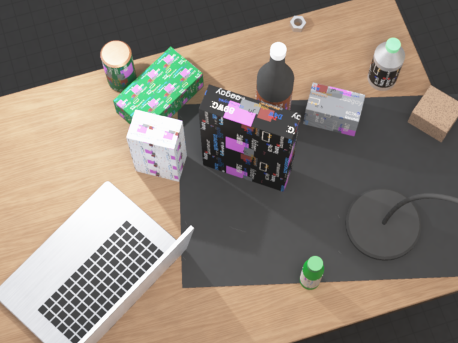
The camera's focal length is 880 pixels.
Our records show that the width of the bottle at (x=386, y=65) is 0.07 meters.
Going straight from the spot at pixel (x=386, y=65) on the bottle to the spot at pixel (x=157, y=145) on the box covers 0.59 meters.
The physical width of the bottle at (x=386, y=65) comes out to 0.07 meters.
